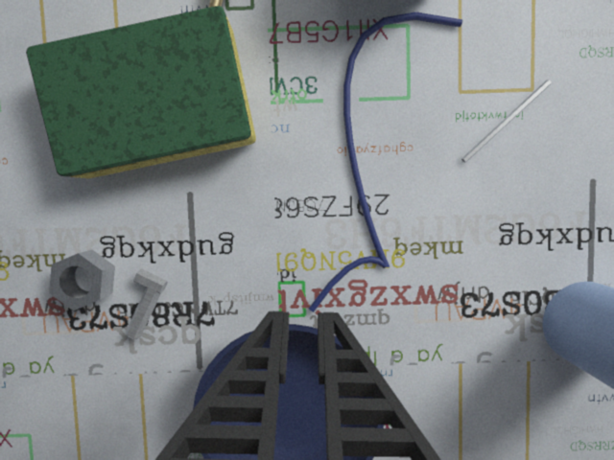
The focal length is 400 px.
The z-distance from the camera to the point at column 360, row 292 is 21.3 centimetres.
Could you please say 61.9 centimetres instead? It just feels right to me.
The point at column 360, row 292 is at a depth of 21.3 centimetres.
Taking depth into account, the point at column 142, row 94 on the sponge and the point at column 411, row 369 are 19.5 centimetres apart.
